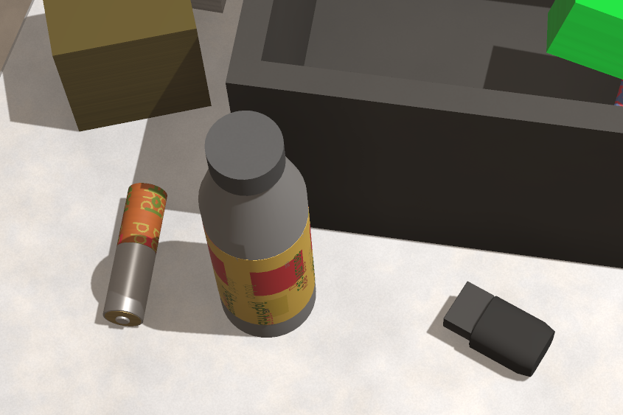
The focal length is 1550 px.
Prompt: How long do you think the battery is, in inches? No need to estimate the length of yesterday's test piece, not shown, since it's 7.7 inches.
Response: 2.7 inches

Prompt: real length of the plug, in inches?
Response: 1.8 inches

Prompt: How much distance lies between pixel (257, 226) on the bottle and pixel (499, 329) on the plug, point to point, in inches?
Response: 5.2 inches

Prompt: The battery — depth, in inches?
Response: 27.5 inches

